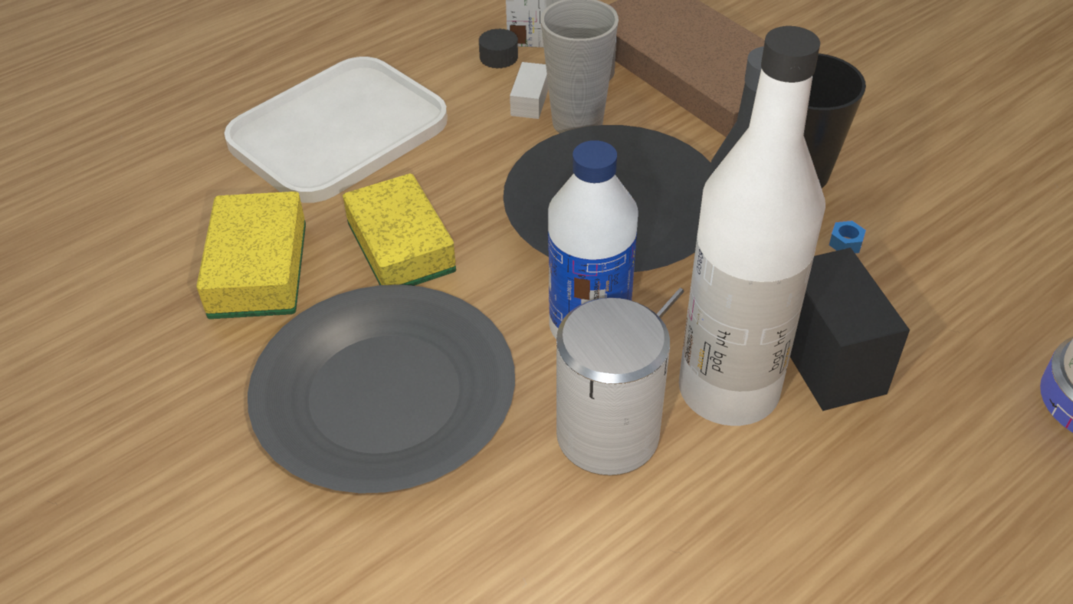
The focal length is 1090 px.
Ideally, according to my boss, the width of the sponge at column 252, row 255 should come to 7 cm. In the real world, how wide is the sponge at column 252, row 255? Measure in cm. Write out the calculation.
Depth ~ 87.9 cm
Endpoints: (203, 255), (302, 255)
Size in the image = 302 - 203 = 99 px
Actual size = depth * size in the image / focal length = 87.9 * 99 / 1090 = 8.0 cm
